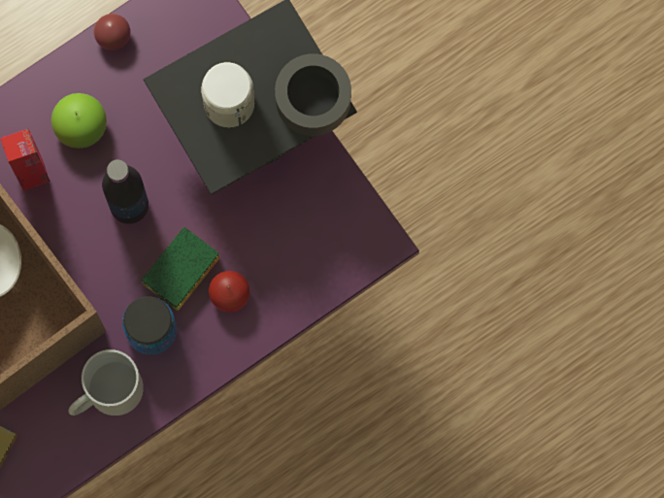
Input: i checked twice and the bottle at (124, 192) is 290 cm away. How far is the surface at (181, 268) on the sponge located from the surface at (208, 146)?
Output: I get 17 cm.
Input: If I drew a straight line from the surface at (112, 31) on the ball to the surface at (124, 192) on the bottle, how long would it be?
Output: I get 25 cm.
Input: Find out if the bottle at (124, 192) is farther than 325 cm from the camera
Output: no
